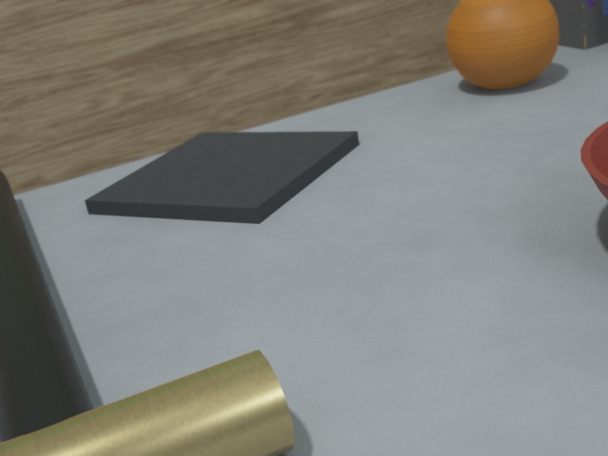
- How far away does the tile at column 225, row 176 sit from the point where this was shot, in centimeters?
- Around 41.8 centimetres.
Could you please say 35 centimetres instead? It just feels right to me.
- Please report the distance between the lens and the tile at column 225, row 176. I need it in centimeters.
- Depth: 41.8 centimetres.
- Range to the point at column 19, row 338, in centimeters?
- Looks like 25.5 centimetres.
